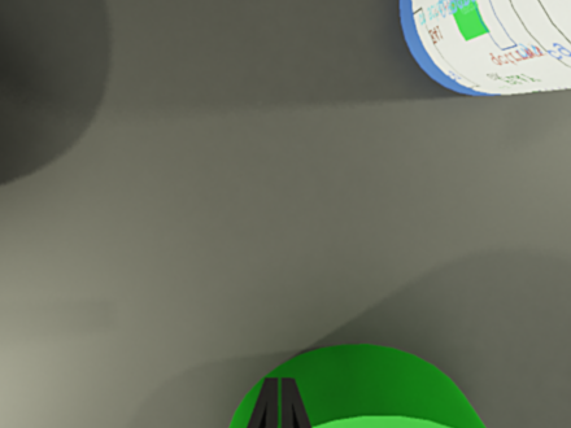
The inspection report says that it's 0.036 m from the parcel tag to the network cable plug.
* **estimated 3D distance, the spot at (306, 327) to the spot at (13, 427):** 0.14 m.
